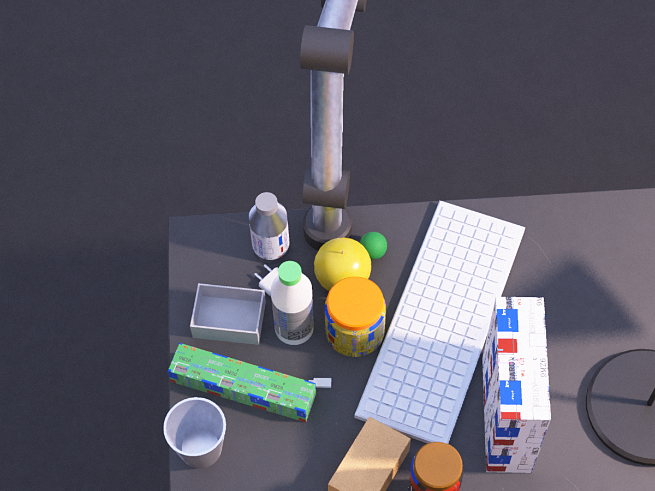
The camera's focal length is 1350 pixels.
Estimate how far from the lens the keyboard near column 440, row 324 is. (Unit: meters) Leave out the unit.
1.88
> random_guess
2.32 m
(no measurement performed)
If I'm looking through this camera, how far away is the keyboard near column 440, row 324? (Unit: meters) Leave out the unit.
1.88
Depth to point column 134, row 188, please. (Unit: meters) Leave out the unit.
2.87
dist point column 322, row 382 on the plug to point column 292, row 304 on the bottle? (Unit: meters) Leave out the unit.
0.14
